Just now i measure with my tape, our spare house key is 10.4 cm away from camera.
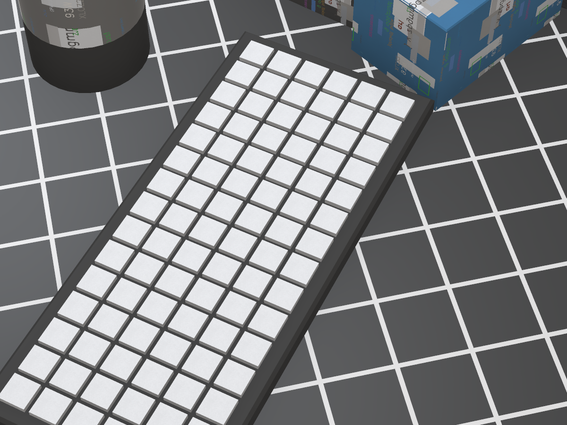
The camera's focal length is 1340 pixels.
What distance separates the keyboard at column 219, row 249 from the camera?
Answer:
Measured from the camera, the keyboard at column 219, row 249 is 74.3 cm away.
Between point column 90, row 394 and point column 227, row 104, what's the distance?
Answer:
Measured point to point, point column 90, row 394 and point column 227, row 104 are 20.8 cm apart.
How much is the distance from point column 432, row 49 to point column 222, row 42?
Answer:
Going straight from point column 432, row 49 to point column 222, row 42 covers 14.6 cm.
